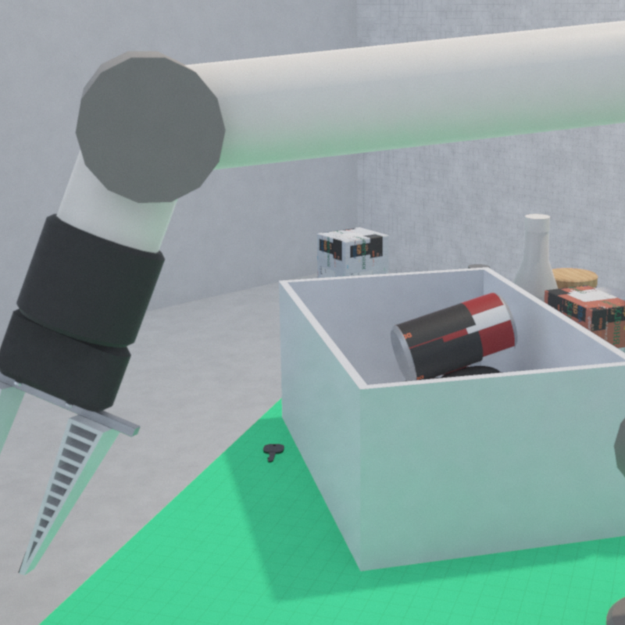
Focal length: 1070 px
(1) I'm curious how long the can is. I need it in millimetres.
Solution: 130
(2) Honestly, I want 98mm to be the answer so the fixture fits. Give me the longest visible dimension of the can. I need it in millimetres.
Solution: 130
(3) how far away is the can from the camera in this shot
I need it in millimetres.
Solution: 1103
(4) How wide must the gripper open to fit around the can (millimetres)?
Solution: 64
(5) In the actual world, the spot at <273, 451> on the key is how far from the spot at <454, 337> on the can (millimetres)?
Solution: 247
